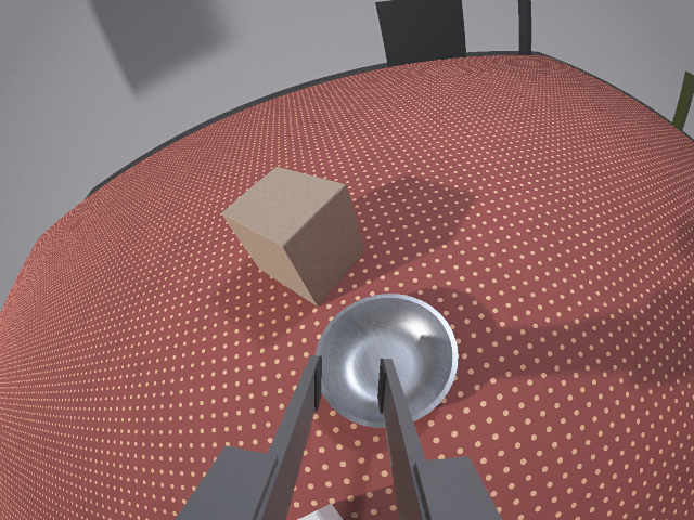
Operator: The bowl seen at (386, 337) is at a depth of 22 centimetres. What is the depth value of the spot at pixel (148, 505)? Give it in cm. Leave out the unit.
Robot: 15.1
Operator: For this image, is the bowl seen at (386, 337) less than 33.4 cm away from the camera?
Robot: yes
